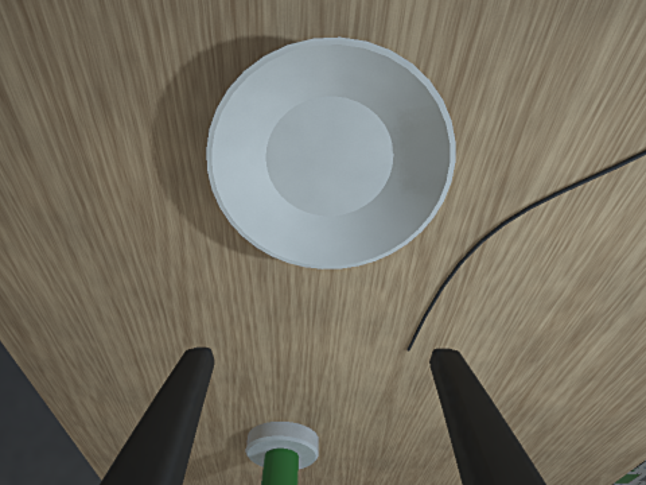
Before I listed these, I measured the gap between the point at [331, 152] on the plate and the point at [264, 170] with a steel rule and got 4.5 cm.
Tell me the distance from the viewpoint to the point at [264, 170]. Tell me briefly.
The camera is 23.4 cm from the point at [264, 170].
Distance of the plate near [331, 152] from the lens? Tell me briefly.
It's 22.8 cm away.
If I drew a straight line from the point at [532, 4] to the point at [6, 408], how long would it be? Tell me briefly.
I get 287.8 cm.
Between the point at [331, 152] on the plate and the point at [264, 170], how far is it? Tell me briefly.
The stated value is 4.5 cm.
